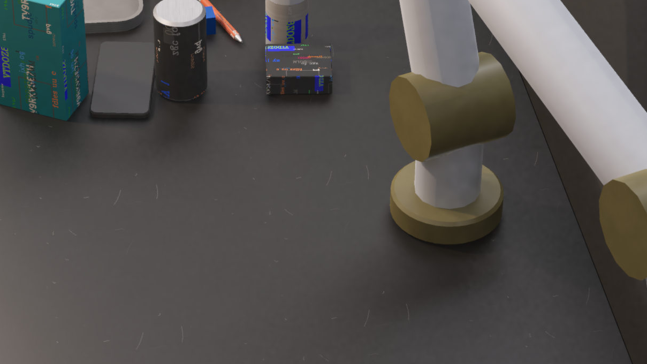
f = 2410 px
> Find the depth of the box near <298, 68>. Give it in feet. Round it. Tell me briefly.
The box near <298, 68> is at a depth of 10 ft.
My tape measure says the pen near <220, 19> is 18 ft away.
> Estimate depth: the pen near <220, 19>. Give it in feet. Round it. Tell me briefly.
The pen near <220, 19> has a depth from the camera of 18 ft.
